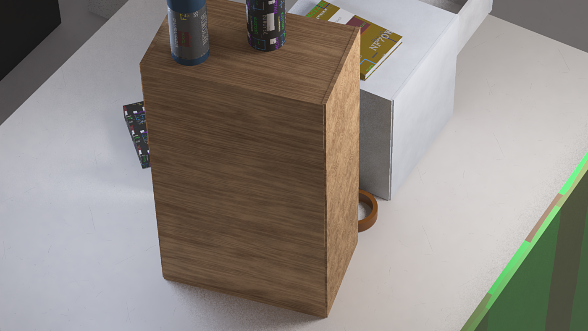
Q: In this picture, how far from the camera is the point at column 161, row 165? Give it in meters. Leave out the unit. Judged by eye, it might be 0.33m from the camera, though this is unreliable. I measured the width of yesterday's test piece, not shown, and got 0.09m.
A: 3.26
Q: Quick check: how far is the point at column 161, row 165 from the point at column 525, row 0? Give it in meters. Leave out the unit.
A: 2.15
